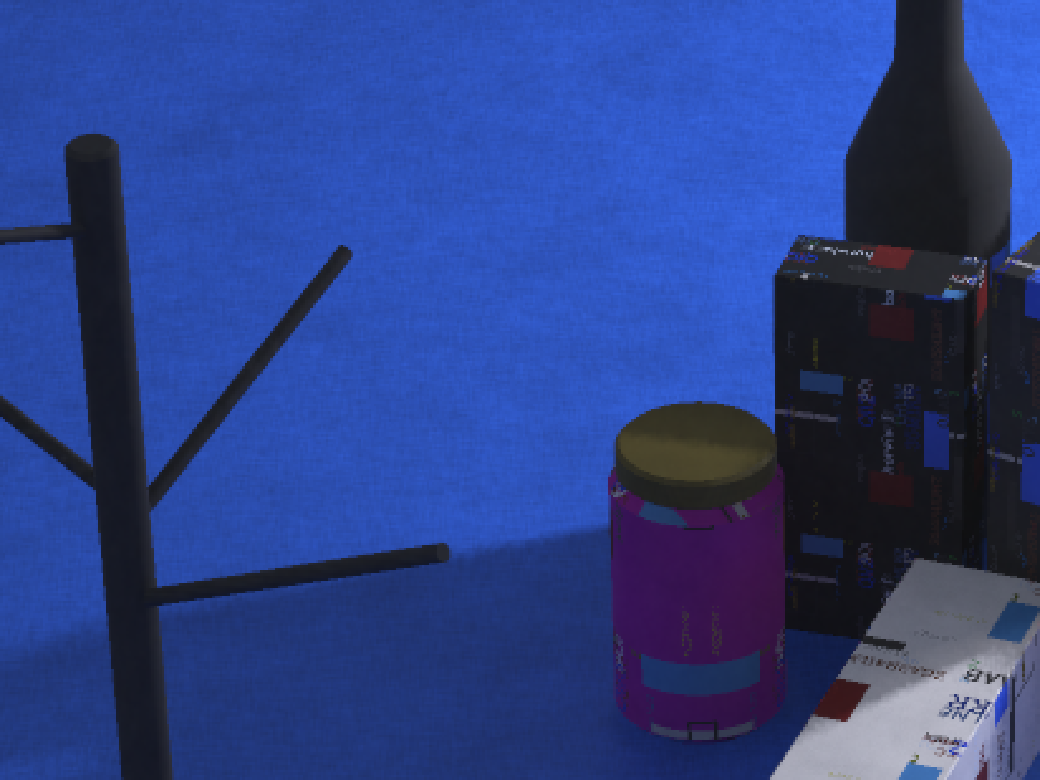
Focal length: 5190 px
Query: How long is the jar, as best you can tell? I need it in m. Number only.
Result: 0.15
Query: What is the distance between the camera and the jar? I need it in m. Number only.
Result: 2.23
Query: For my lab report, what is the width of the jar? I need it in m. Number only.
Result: 0.07
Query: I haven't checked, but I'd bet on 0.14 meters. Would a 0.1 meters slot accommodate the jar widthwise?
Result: yes
